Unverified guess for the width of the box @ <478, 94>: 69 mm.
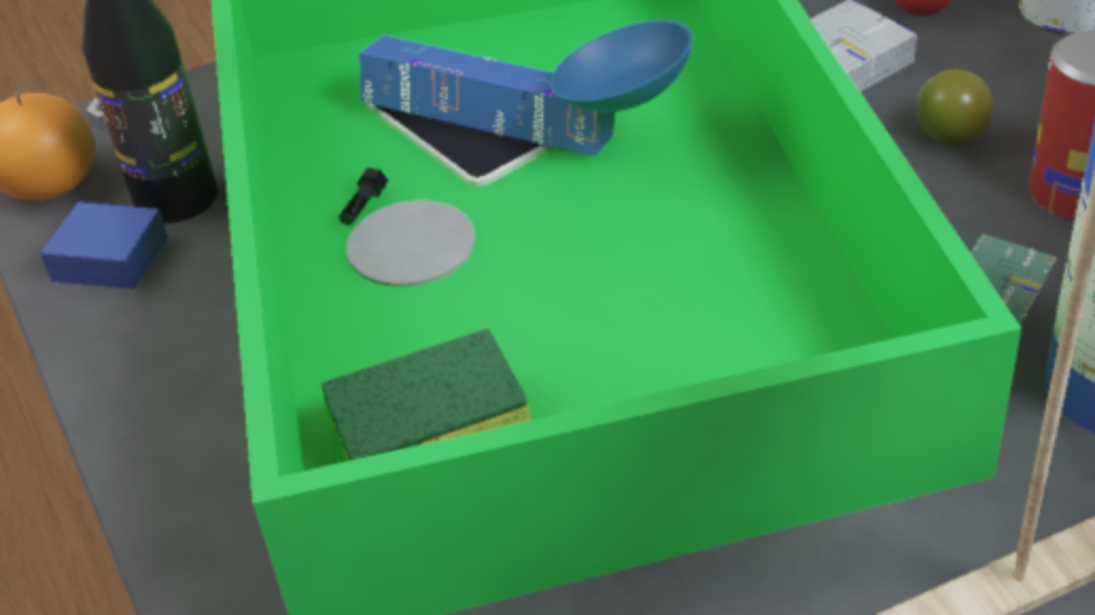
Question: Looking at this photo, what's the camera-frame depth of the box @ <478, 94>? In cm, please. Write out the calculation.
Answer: True size ≈ 5.3 cm
Edges: (478, 129), (494, 61)
Apparent size = √((494 − 478)² + (129 − 61)²) = 70 px
Focal length ≈ 1460 px
Depth = focal length × true size / apparent size = 1460 × 5.3 / 70 = 110.5 cm
